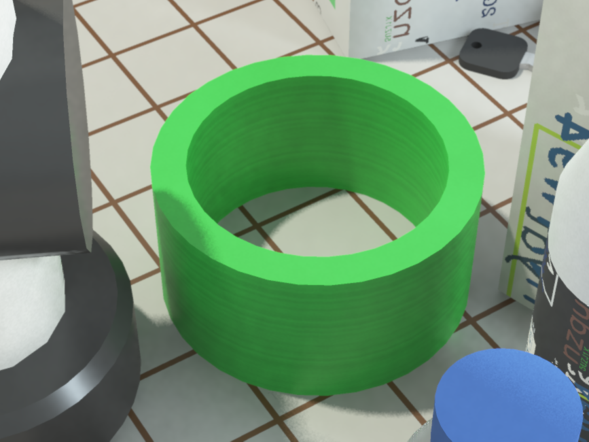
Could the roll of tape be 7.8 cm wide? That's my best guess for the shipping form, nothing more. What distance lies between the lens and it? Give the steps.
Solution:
Actual span ≈ 9.2 cm
Opposite edges: (158, 241), (479, 208)
Apparent span = √((479 − 158)² + (241 − 208)²) = 323 px
Focal length ≈ 1380 px
Distance from the camera = focal length × actual span ÷ apparent span = 1380 × 9.2 ÷ 323 = 39.3 cm
